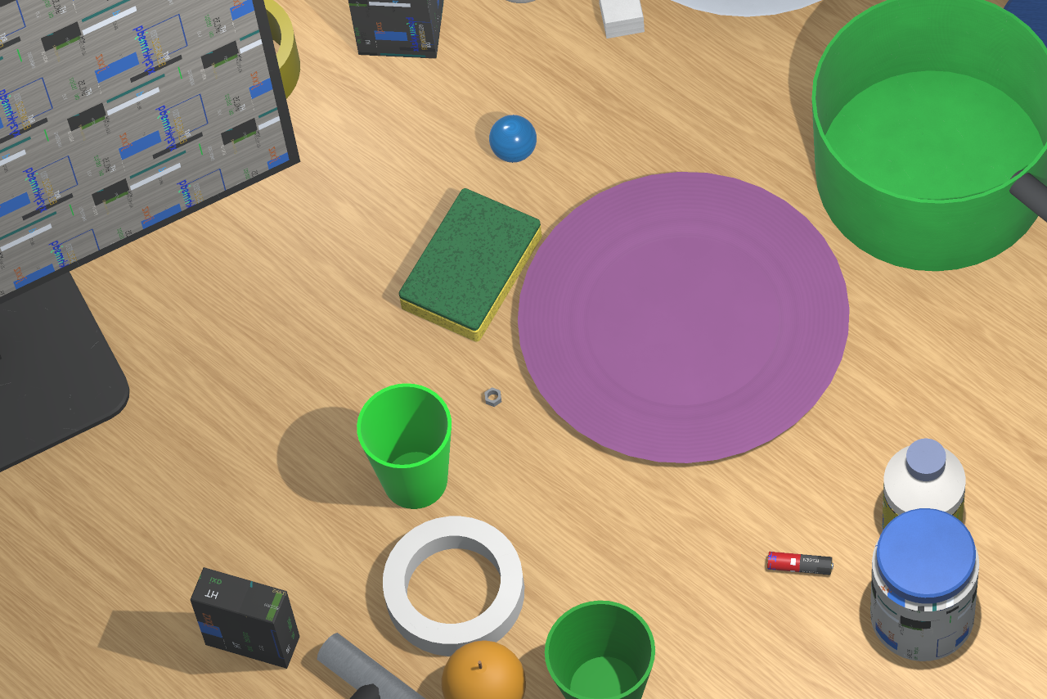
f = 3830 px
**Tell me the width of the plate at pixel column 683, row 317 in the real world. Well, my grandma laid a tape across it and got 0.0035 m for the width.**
0.0035 m can't be right. It looks like about 0.27 m.

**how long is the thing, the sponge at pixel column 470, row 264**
0.12 m

